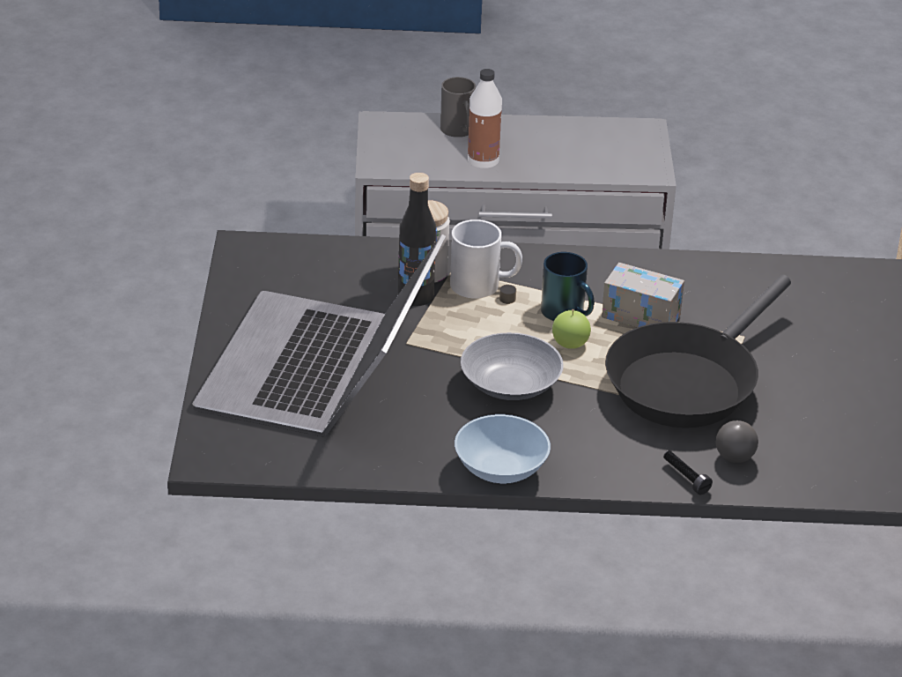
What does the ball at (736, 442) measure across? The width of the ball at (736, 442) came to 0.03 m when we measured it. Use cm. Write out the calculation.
Actual size ≈ 3.0 cm (given)
So the width is 3.0 cm.
